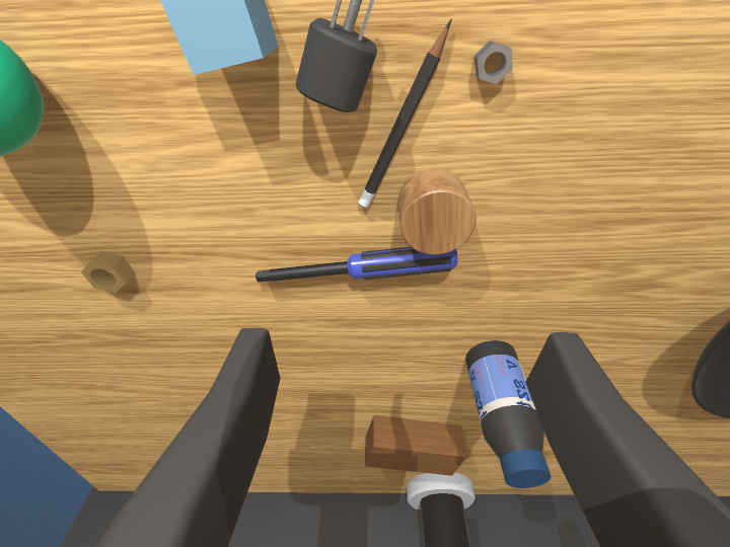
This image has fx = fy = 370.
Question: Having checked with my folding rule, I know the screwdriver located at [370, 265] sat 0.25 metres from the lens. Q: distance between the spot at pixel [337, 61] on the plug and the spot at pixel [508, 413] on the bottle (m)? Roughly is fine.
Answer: About 0.25 metres.

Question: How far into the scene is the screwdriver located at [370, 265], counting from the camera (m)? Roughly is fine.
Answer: 0.25 metres.

